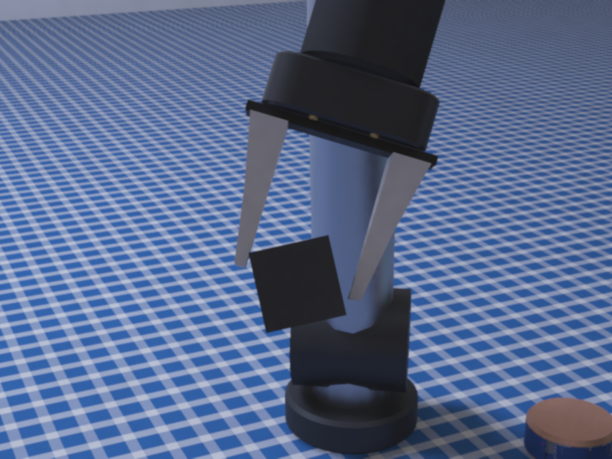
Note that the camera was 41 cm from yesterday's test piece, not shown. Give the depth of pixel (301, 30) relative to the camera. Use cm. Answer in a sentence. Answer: Pixel (301, 30) has a depth from the camera of 319.2 cm.
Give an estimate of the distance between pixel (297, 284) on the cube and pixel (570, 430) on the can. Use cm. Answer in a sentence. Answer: The Euclidean distance from pixel (297, 284) on the cube to pixel (570, 430) on the can measures 49.8 cm.
